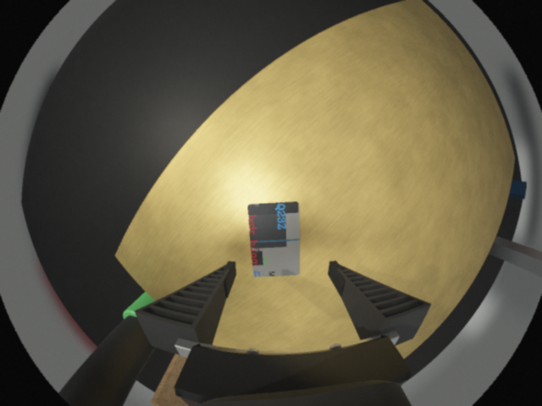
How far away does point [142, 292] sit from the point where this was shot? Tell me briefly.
Approximately 1124mm.

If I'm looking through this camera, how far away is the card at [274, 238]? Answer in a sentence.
The camera is 188mm from the card at [274, 238].

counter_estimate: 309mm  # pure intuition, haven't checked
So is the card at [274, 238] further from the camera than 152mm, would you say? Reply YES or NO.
YES

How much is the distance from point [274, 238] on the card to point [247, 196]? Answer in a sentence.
I'd say 54mm.

